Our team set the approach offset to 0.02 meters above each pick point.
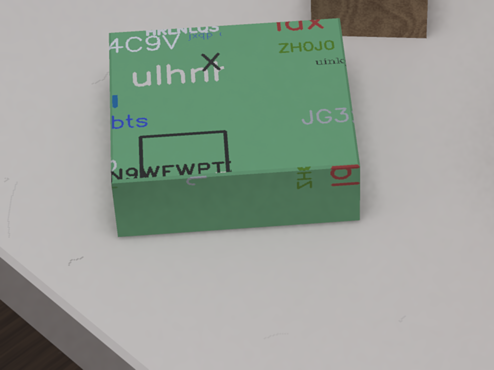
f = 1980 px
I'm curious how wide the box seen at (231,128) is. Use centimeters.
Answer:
8.1
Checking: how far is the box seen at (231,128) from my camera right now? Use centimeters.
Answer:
65.6
